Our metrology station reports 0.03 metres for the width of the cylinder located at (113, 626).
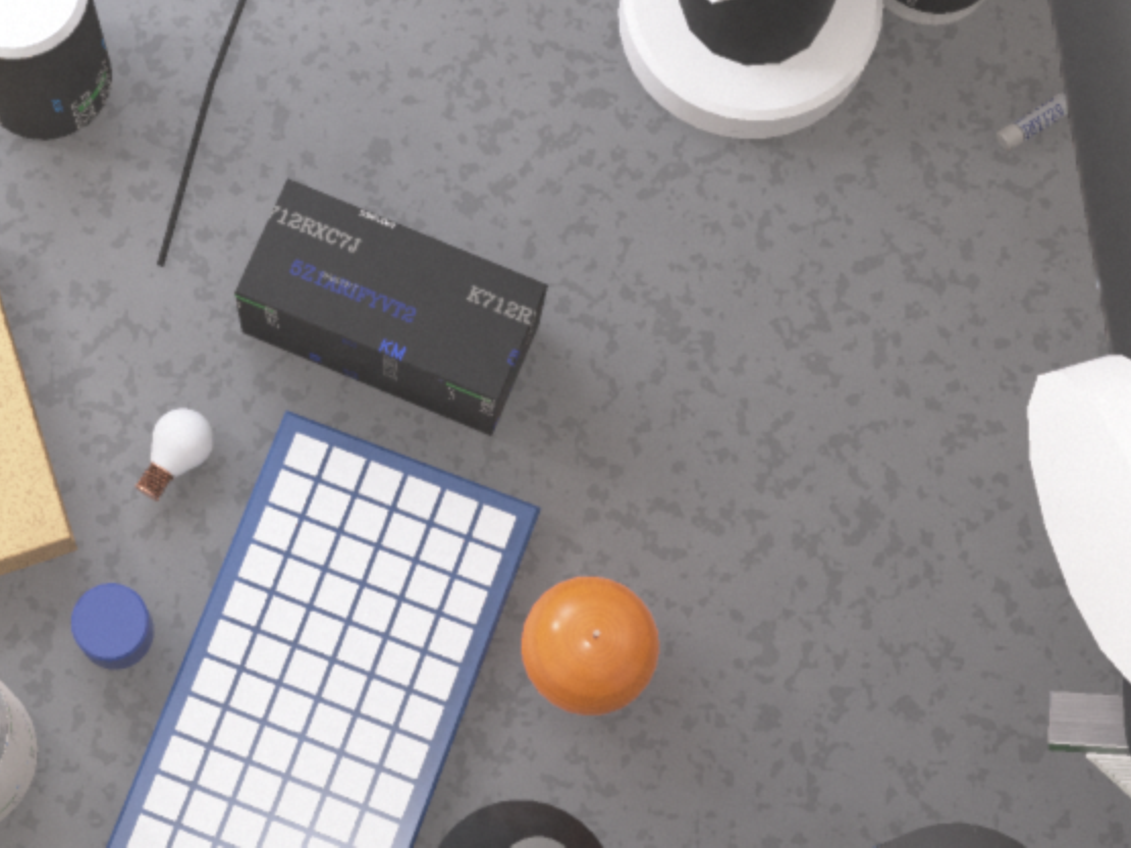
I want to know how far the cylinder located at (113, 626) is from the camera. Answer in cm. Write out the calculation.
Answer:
True size ≈ 3.0 cm (given)
Edges: (77, 643), (145, 610)
Size in the image = √((145 − 77)² + (643 − 610)²) = 76 px
Focal length ≈ 2640 px
Distance from the camera = focal length × true size ÷ size in the image = 2640 × 3.0 ÷ 76 = 104.2 cm
